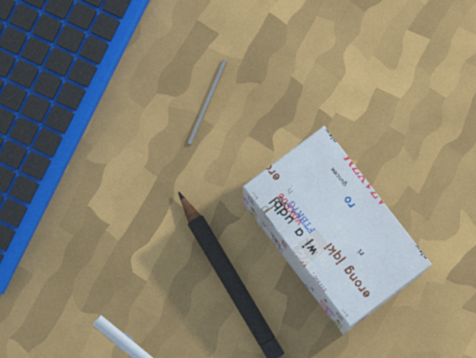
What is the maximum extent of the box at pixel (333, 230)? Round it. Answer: 12 cm
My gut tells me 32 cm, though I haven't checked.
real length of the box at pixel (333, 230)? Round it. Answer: 12 cm
